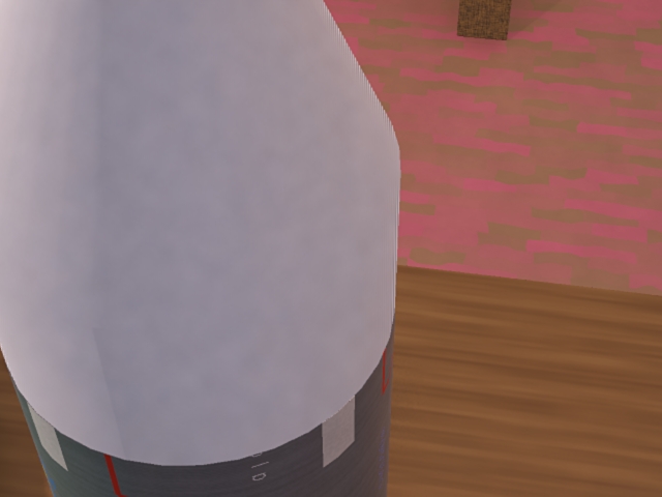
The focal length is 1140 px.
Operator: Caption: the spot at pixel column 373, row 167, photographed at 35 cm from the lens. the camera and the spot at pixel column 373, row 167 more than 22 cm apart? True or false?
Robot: True.
